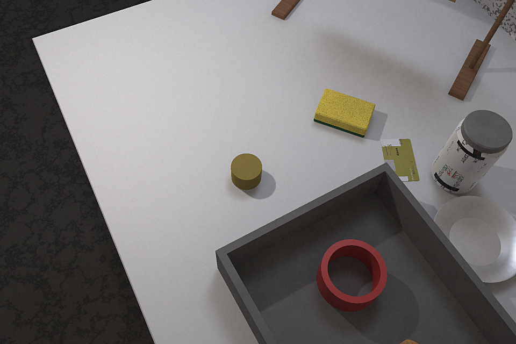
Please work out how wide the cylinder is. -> roughly 4.9 centimeters
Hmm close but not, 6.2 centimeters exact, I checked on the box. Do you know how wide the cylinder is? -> 6.2 centimeters
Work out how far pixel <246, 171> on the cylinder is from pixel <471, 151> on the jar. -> roughly 43.5 centimeters
